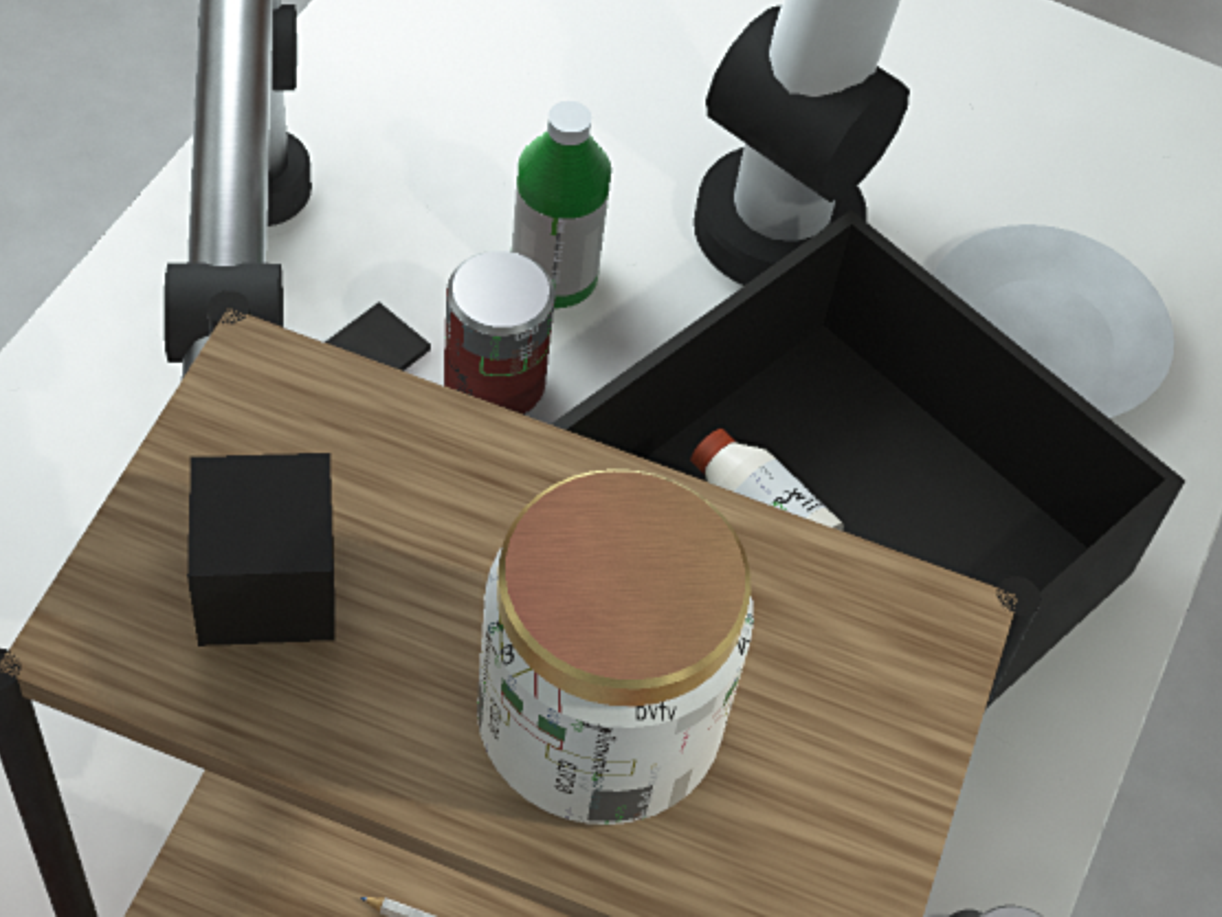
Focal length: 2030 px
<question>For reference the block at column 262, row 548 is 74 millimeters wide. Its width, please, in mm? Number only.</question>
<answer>74</answer>
